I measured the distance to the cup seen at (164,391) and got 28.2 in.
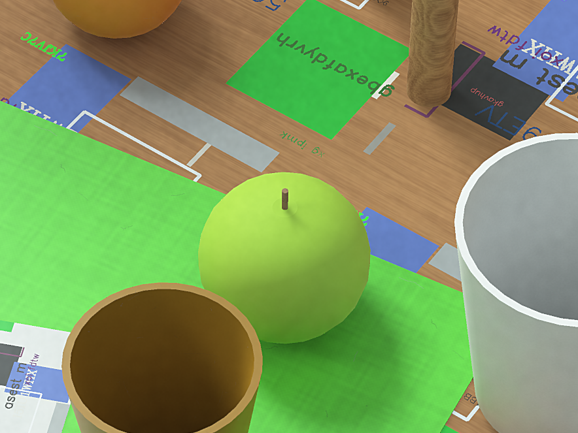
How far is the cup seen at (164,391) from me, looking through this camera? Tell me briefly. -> 28.2 in, as you mentioned.
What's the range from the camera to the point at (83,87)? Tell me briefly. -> 32 in from the camera.
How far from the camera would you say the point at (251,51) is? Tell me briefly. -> 32.4 in from the camera.
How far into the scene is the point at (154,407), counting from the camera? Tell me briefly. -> Depth: 28.3 in.
